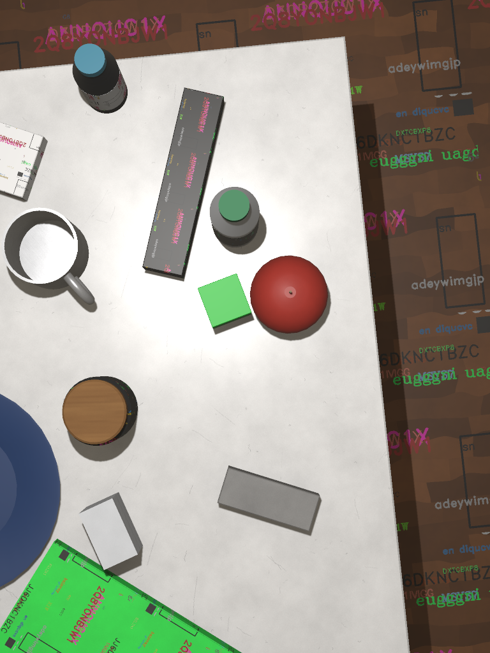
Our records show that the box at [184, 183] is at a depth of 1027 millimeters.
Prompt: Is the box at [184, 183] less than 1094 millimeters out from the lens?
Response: yes

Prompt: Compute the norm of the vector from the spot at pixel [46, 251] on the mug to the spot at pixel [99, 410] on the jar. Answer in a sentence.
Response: It comes to 175 millimeters.

